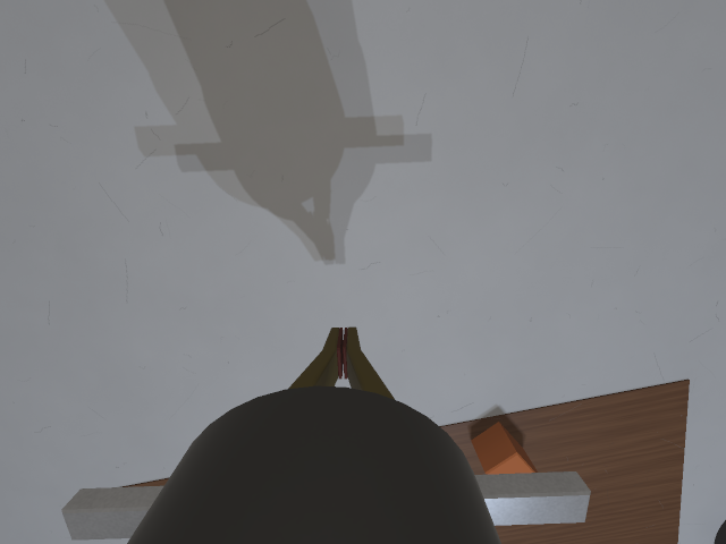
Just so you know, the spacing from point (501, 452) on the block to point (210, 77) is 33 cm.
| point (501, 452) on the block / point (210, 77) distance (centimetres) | 33 |
